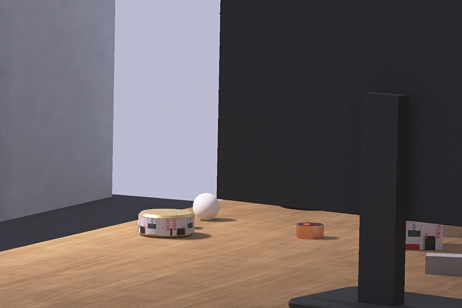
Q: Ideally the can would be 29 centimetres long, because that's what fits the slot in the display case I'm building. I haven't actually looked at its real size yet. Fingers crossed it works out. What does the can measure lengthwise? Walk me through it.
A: Distance ≈ 409.2 cm
Opposite edges: (138, 223), (194, 223)
Apparent span = 194 - 138 = 56 px
Focal length ≈ 2710 px
Actual span = distance × apparent span / focal length = 409.2 × 56 / 2710 = 8.5 cm
